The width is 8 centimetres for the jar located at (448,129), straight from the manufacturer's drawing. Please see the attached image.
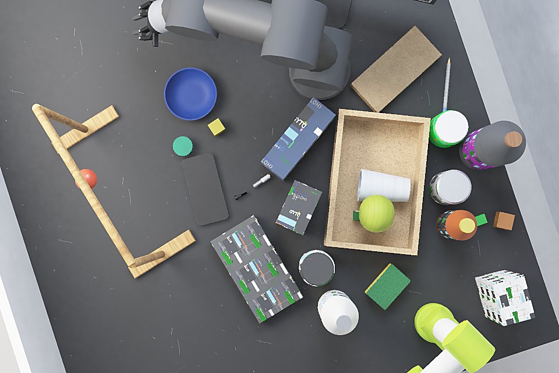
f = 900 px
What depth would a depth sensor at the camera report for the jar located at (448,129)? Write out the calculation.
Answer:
True size = 8.0 cm (your figure)
Edge pixels: (430, 128), (467, 128)
Size in the image = 467 - 430 = 37 px
Depth = focal length * true size / size in the image = 900 * 8.0 / 37 = 194.6 cm
